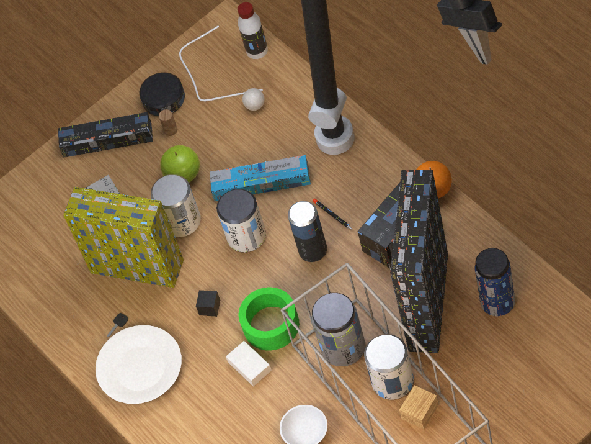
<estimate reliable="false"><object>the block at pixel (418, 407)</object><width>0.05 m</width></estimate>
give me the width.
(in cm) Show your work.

Distance ≈ 353.8 cm
Edge pixels: (405, 399), (432, 415)
Size in pixels = √((432 - 405)² + (415 - 399)²) = 31 px
Focal length ≈ 2070 px
Actual size = distance · size in pixels / focal length = 353.8 · 31 / 2070 = 5.3 cm
